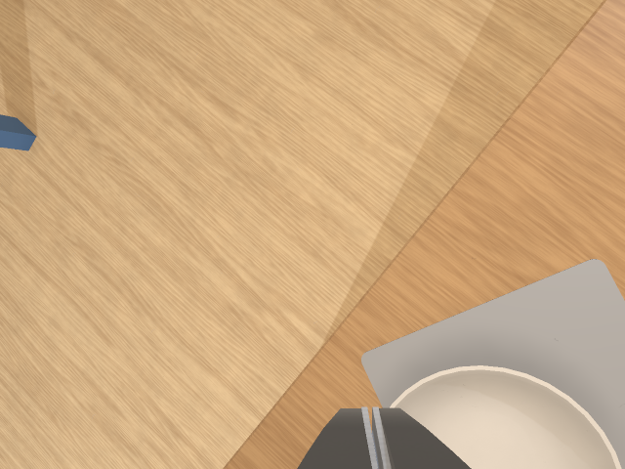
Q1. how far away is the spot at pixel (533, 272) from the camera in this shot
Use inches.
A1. 15.1 inches

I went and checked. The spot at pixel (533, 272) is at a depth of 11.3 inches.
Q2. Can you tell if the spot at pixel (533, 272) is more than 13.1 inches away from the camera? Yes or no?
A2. no

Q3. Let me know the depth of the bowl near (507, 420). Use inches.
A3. 11.5 inches

